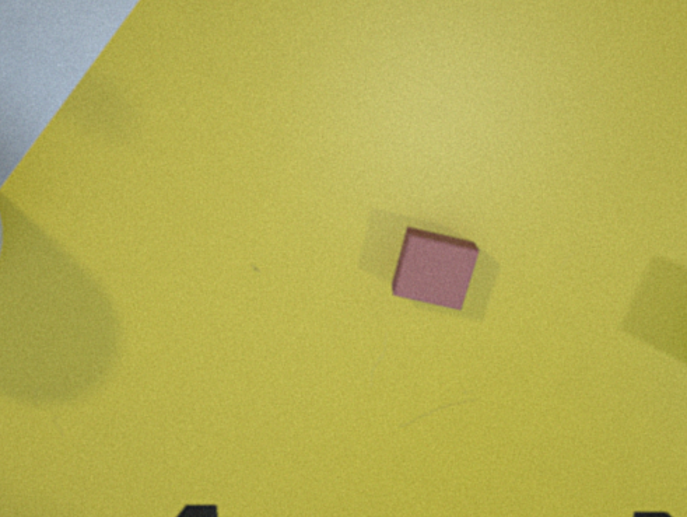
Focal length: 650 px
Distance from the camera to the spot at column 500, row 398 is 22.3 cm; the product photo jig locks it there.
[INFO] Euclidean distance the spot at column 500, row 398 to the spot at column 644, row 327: 5.4 cm
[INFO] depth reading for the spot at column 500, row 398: 22.3 cm
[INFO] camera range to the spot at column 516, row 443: 22.8 cm
